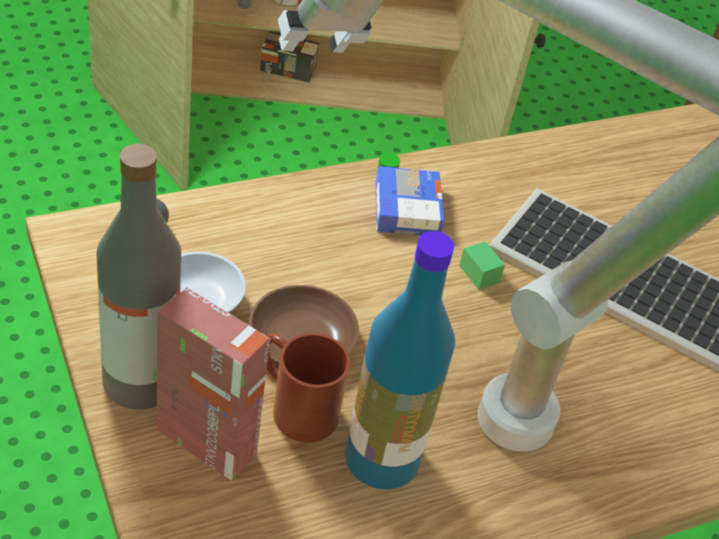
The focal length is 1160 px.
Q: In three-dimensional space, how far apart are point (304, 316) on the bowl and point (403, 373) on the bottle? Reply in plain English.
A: Straight-line distance, point (304, 316) on the bowl to point (403, 373) on the bottle: 28.4 centimeters.
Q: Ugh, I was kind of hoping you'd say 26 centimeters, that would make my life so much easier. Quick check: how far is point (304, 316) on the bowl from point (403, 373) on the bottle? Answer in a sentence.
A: In the real scene, point (304, 316) on the bowl and point (403, 373) on the bottle are separated by 28.4 centimeters, point to point.
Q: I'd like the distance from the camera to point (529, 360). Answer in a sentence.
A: The depth at point (529, 360) is 110.6 centimeters.
